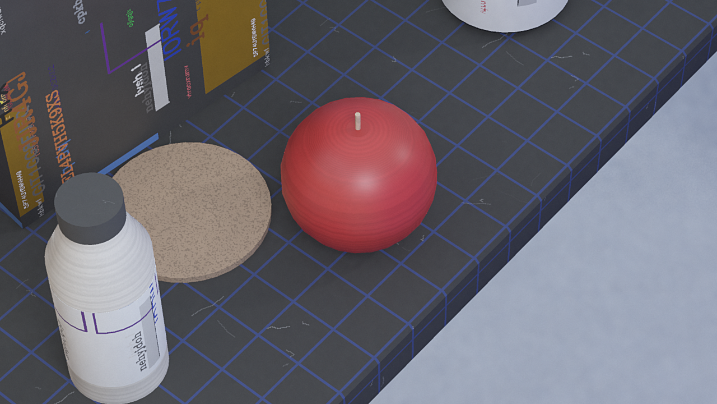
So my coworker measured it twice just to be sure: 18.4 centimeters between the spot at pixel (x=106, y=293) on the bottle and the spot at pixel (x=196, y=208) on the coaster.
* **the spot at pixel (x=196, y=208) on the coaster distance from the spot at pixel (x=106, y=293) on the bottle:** 18.4 centimeters
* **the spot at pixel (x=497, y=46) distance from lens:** 142.1 centimeters
